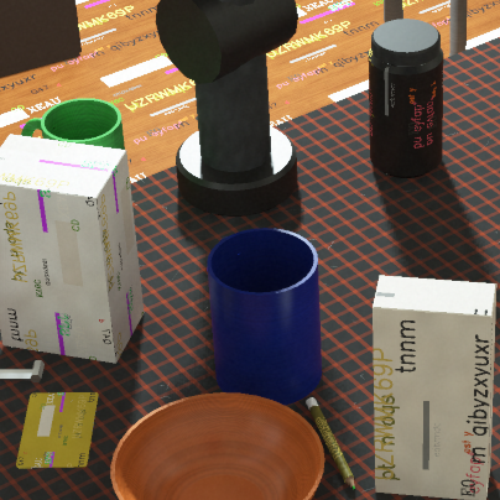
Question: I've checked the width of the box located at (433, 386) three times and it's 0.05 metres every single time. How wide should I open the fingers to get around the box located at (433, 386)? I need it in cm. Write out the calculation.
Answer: Actual size: about 5.0 cm (from the question)
So the width is 5.0 cm.
